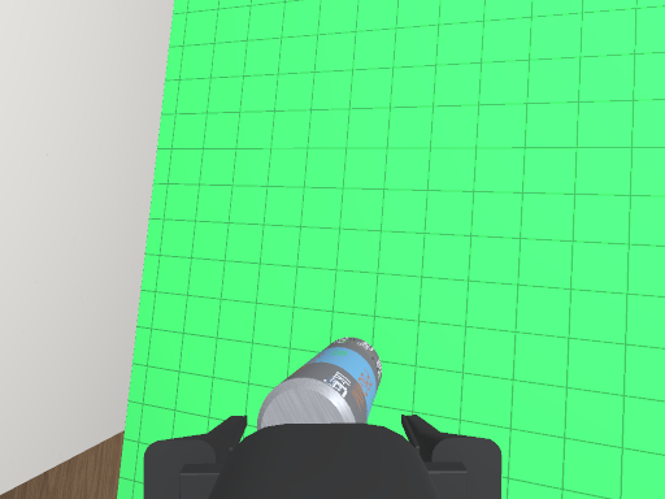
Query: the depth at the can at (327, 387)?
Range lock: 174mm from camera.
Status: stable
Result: 174mm
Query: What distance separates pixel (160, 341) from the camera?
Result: 348mm
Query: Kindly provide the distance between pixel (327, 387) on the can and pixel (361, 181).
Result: 192mm
